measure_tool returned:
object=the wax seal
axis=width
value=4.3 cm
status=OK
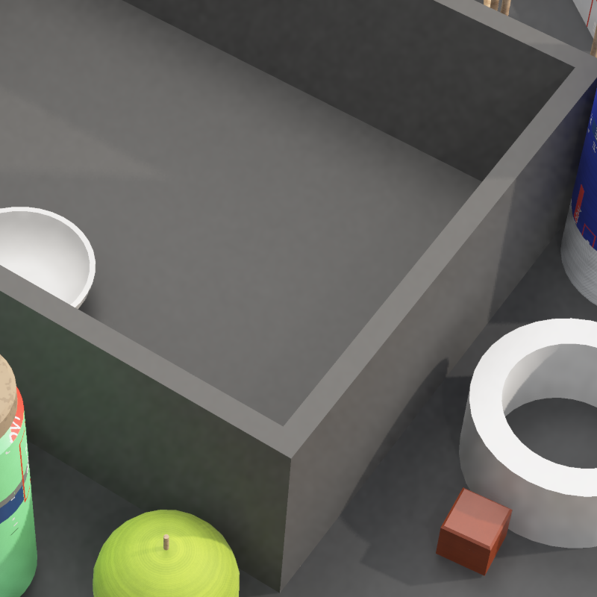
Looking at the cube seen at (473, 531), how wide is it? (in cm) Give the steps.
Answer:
Depth ≈ 104.8 cm
Opposite edges: (445, 518), (501, 544)
Apparent size = √((501 - 445)² + (544 - 518)²) = 62 px
Focal length ≈ 2140 px
Actual size = depth × apparent size / focal length = 104.8 × 62 / 2140 = 3.0 cm
